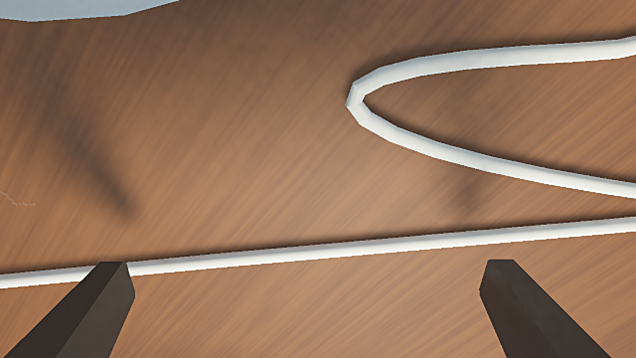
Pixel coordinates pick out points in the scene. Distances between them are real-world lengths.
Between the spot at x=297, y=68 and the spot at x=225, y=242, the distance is 55mm.
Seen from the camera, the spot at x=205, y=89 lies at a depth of 92mm.
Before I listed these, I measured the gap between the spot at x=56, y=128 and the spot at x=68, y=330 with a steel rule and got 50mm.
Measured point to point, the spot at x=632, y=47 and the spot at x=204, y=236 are 115mm apart.
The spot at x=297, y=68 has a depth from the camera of 91mm.
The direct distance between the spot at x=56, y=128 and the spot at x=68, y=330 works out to 50mm.
